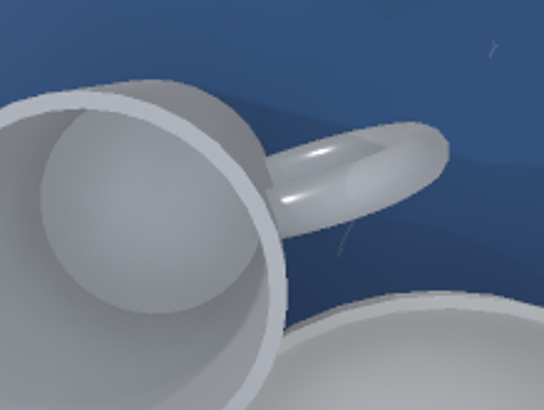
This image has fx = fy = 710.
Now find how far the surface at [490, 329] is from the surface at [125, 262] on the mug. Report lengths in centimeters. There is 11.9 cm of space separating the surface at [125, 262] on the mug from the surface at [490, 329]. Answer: 11.9
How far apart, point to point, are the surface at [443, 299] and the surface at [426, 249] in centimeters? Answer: 5.6
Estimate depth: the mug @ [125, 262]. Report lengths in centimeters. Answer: 24.5
